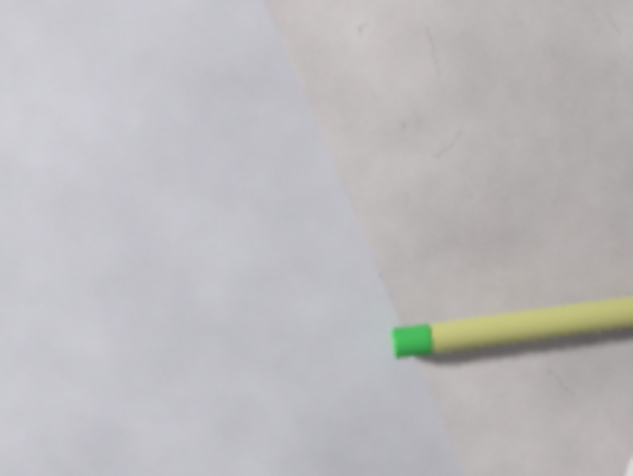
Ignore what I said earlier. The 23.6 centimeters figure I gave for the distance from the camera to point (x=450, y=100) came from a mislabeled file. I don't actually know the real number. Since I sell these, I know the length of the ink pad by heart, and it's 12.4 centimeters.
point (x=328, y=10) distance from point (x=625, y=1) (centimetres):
9.9
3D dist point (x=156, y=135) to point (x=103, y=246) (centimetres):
4.2
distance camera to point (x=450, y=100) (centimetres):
29.7
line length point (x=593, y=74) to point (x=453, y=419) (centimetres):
13.2
